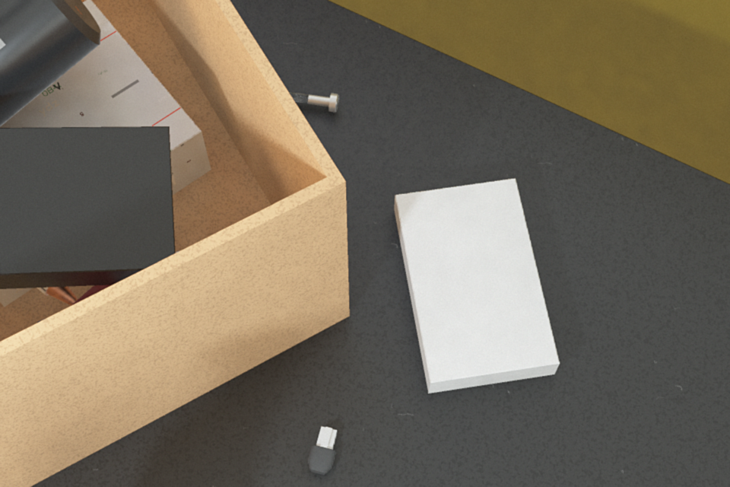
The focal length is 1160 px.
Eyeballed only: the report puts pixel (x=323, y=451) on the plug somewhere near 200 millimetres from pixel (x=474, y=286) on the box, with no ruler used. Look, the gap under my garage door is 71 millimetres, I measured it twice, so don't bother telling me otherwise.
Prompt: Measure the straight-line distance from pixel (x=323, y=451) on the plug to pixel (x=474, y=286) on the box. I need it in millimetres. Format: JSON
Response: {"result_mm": 166}

